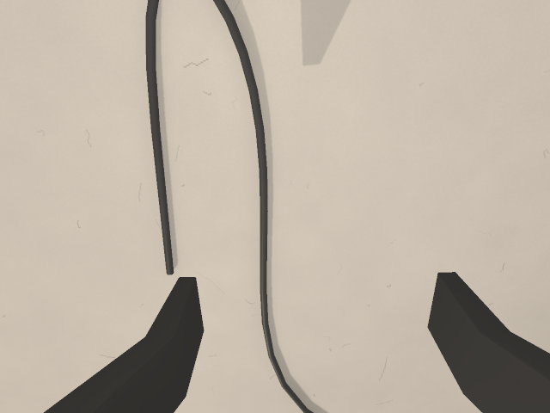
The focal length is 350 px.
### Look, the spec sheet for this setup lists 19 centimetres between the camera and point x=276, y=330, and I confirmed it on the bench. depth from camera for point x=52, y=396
20.9 centimetres from the camera.

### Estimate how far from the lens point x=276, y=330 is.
19 centimetres from the camera.

